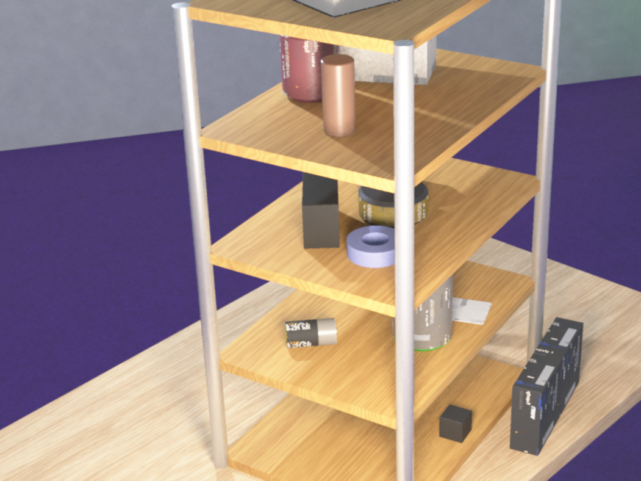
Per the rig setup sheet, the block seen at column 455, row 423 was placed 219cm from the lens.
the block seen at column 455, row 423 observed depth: 219cm
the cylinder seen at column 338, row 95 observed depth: 185cm
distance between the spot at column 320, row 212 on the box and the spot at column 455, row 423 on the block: 48cm
